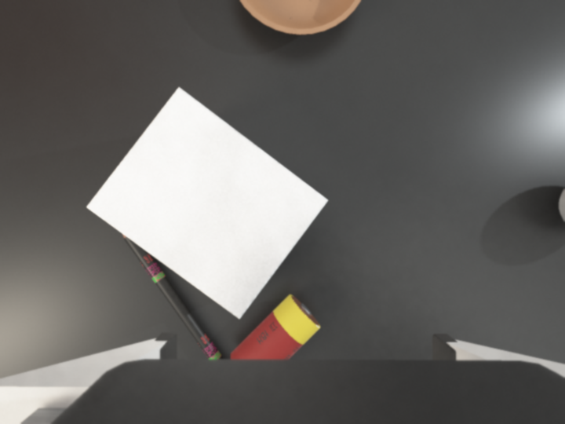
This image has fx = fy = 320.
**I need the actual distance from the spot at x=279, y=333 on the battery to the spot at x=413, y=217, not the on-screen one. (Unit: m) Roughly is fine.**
0.11 meters

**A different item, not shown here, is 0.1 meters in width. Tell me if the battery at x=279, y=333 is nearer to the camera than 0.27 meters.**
Yes

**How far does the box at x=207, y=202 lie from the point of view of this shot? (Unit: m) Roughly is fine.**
0.15 meters

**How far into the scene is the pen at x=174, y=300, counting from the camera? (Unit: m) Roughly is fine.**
0.2 meters

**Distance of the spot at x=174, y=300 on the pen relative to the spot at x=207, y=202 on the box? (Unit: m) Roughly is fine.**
0.08 meters

